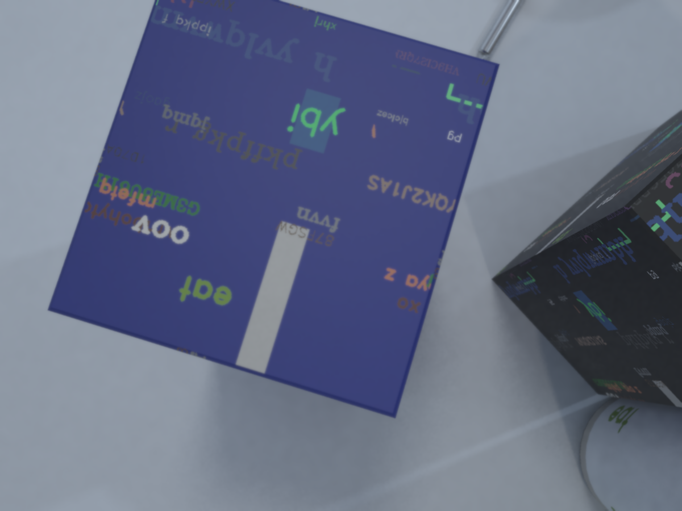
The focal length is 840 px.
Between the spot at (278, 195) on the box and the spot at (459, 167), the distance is 1.3 inches.
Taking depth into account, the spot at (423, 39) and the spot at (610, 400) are 6.7 inches apart.
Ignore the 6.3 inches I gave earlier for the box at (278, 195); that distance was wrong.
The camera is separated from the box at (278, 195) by 6.1 inches.
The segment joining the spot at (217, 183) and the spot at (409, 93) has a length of 1.6 inches.
